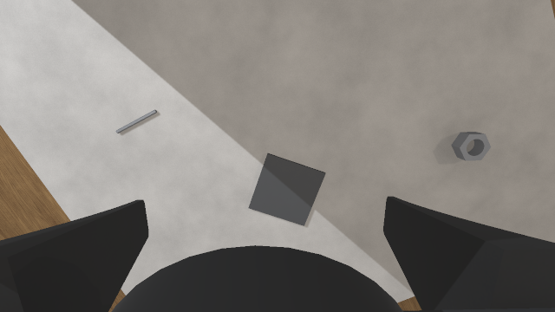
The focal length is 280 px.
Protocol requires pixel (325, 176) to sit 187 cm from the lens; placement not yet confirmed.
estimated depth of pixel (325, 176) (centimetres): 28
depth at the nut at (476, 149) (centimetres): 27
